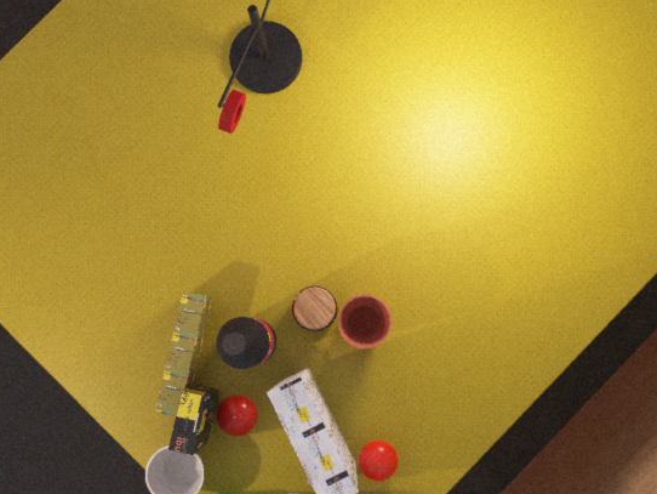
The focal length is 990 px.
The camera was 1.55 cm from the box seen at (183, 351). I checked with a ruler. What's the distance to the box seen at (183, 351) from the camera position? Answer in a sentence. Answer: That 1.55 cm doesn't fit this picture. I'd estimate 1.55 m.
